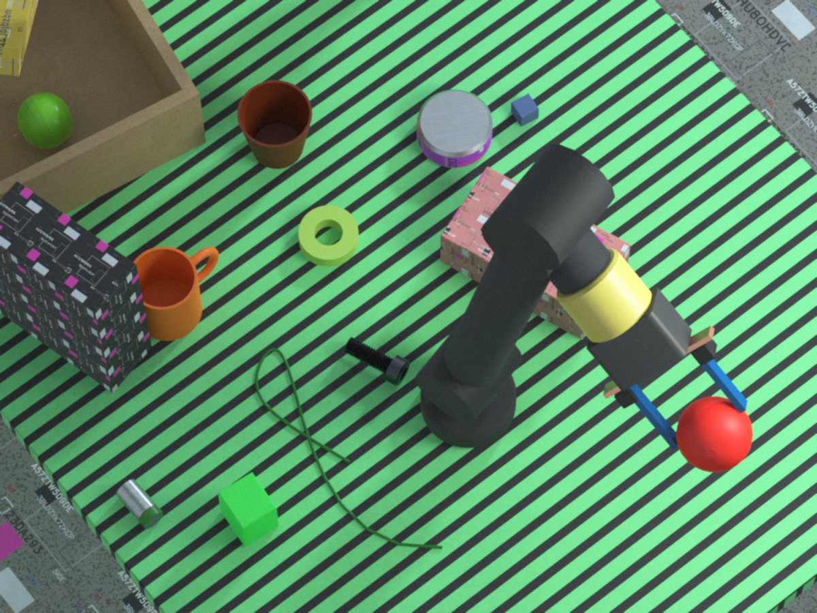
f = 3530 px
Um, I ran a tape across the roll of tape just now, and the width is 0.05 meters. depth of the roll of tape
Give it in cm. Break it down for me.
Real span = 5.0 cm (given)
Endpoints: (299, 236), (358, 236)
Apparent span = 358 - 299 = 59 px
Depth = focal length * real span / apparent span = 3530 * 5.0 / 59 = 299.2 cm
